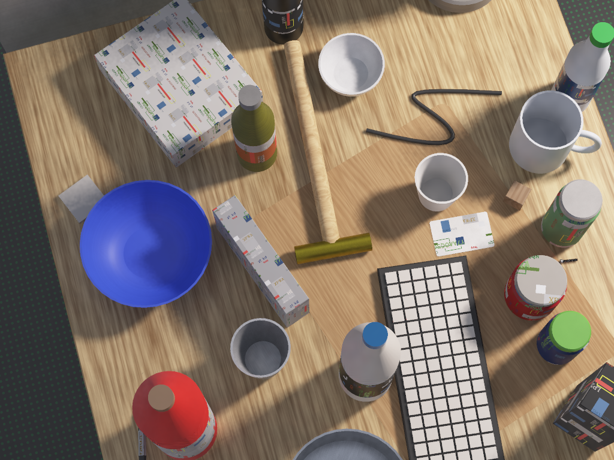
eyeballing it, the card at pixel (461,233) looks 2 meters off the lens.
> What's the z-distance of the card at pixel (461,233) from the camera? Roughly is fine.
1.9 meters.
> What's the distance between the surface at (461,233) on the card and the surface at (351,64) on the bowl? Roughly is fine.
0.3 meters.
